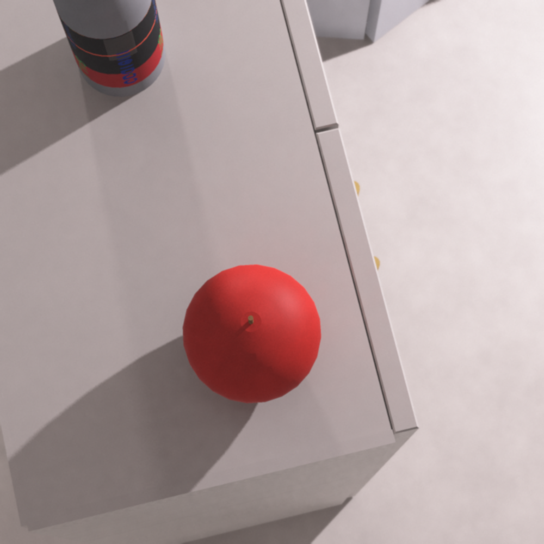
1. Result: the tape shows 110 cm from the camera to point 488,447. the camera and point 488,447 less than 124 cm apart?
yes
